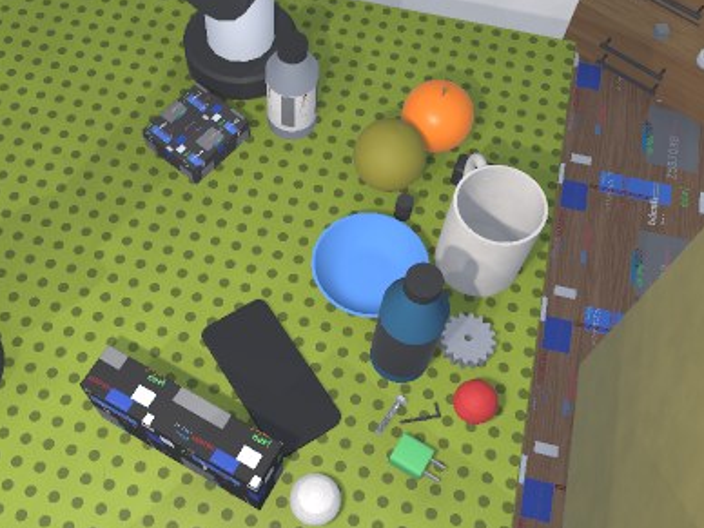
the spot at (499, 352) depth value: 771 mm
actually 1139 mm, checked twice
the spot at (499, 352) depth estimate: 1139 mm
